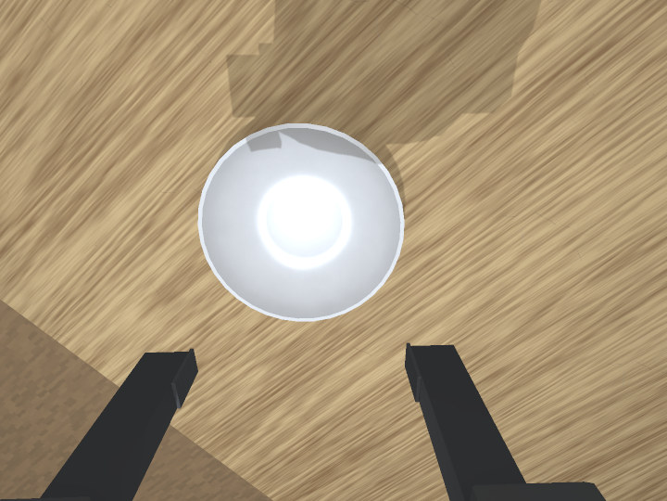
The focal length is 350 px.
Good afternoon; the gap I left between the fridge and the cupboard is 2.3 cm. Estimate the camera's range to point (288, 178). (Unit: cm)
About 28.5 cm
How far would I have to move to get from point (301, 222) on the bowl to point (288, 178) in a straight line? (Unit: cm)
About 3.8 cm
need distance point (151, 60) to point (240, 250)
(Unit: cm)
About 15.5 cm
